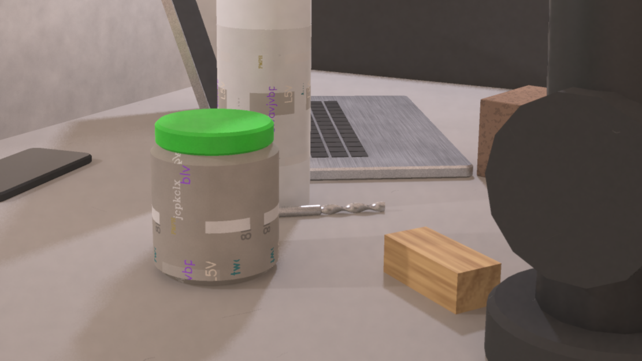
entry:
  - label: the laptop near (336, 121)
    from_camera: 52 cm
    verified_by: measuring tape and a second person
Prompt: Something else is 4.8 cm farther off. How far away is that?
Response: 56.8 cm

